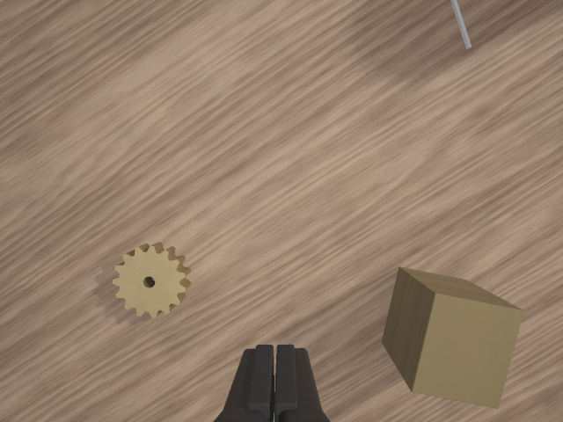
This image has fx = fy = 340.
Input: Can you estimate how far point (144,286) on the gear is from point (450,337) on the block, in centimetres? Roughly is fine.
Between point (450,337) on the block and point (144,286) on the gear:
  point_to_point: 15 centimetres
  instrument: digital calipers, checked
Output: 15 centimetres.
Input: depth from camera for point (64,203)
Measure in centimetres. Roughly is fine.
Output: 19 centimetres.
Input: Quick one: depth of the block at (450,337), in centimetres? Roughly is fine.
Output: 14 centimetres.
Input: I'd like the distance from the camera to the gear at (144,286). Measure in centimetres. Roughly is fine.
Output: 18 centimetres.
